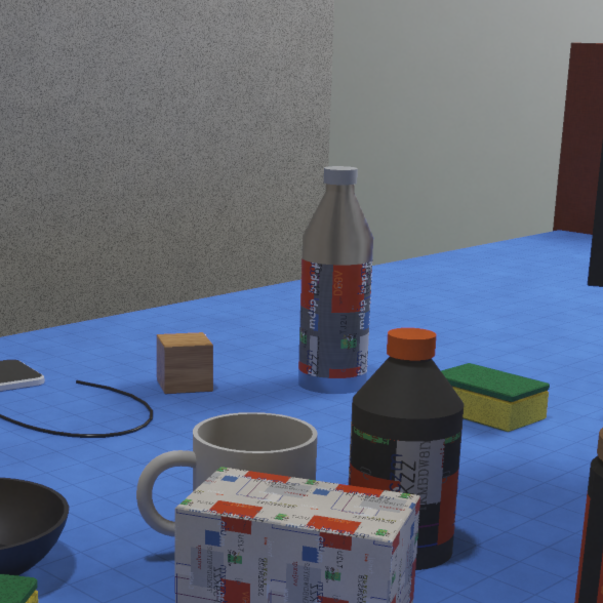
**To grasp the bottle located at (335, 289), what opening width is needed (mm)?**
62 mm.

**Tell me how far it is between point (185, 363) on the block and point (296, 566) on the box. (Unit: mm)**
489 mm.

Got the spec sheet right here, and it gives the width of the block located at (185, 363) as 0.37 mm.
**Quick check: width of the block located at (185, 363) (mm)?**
0.37 mm can't be right. It looks like about 51 mm.

